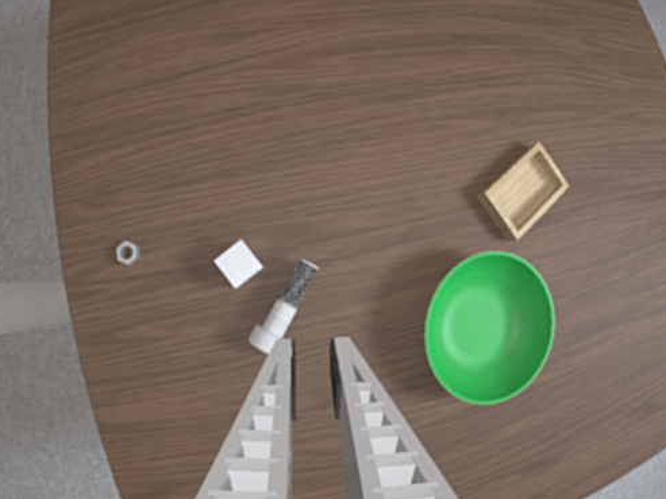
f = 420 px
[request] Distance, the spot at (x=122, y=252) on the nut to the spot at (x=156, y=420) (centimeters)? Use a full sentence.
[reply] Going straight from the spot at (x=122, y=252) on the nut to the spot at (x=156, y=420) covers 16.4 cm.
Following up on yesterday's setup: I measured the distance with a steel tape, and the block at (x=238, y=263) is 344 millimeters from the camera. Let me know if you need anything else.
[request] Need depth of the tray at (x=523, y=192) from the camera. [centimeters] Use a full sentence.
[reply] The tray at (x=523, y=192) is at a depth of 41.6 cm.
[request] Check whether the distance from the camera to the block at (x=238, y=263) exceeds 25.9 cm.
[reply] yes
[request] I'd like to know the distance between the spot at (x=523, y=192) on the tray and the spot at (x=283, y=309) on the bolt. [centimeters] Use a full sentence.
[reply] The vector from the spot at (x=523, y=192) on the tray to the spot at (x=283, y=309) on the bolt has a length of 28 cm.
